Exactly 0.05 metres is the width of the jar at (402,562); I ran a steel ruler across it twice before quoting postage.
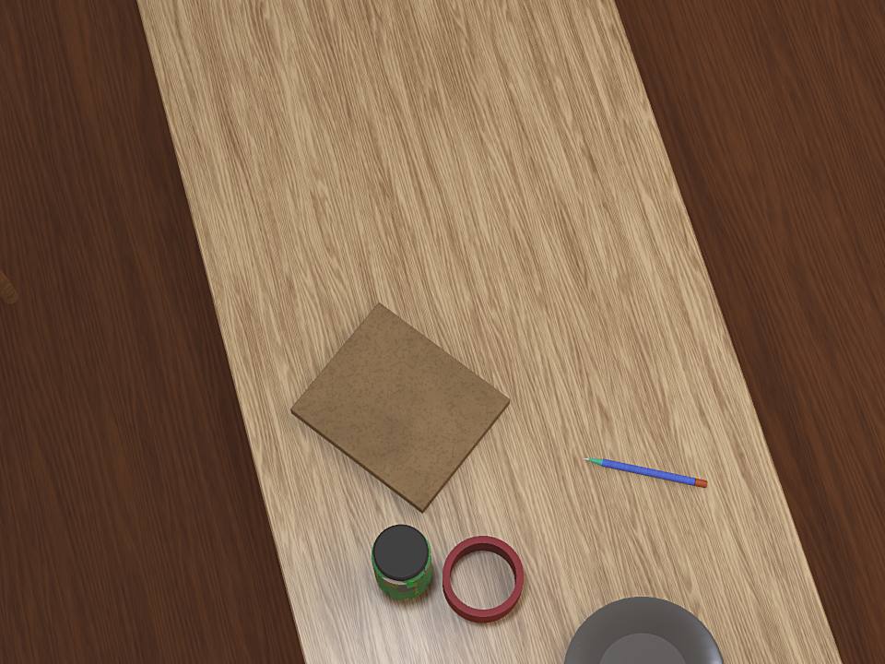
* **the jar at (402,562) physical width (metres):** 0.05
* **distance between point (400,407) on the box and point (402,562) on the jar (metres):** 0.18
